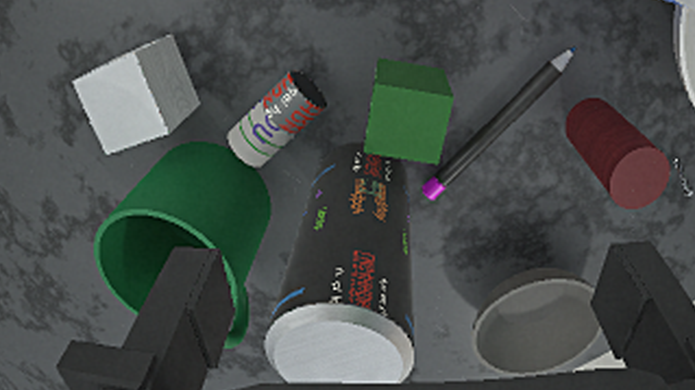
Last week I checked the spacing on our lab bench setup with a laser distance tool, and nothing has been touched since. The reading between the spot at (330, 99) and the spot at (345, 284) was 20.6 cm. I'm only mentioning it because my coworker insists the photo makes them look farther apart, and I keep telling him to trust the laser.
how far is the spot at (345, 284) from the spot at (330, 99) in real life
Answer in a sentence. I'll go with the given 20.6 cm.
